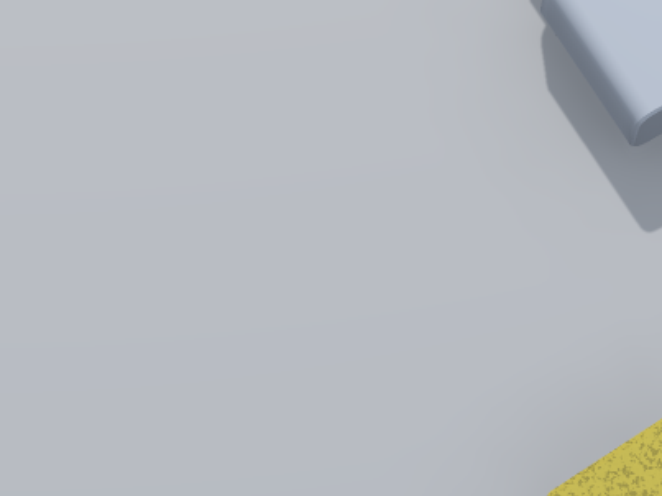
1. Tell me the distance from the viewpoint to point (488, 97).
Looks like 131cm.
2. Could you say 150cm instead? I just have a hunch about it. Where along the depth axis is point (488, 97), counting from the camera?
I'd say 131cm.
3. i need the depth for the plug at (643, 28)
Roughly 129cm.
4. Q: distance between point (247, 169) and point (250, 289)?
Approximately 3cm.
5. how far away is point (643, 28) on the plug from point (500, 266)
Somewhere around 7cm.
